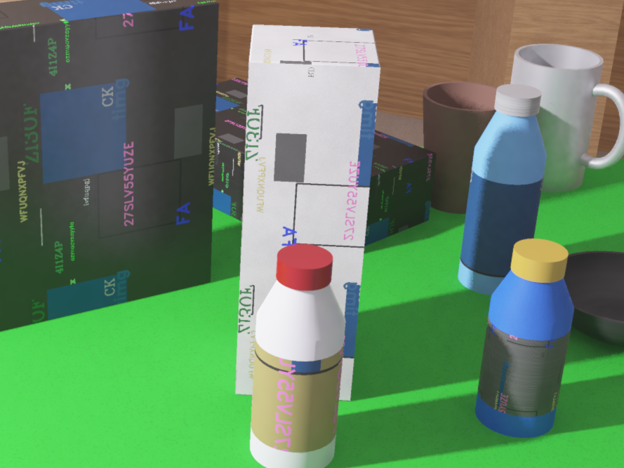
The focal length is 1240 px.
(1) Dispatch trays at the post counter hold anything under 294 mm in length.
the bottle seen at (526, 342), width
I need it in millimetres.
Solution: about 46 mm
